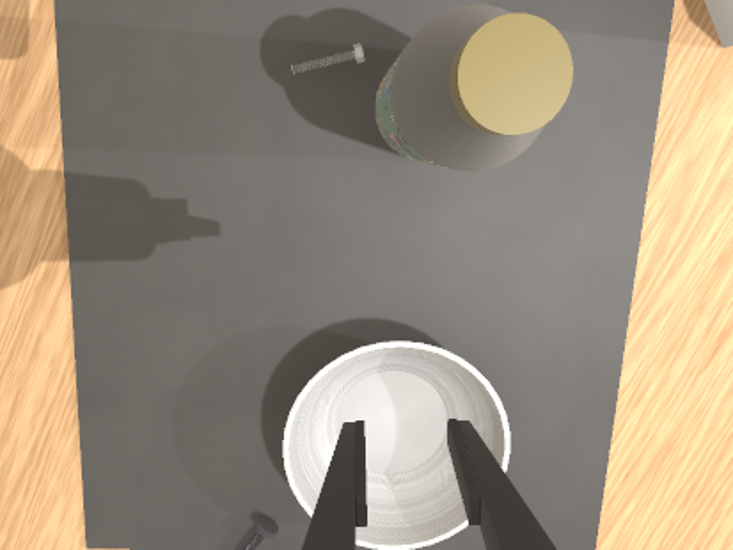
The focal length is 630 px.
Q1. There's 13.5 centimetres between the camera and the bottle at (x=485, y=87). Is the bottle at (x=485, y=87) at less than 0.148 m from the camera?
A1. yes

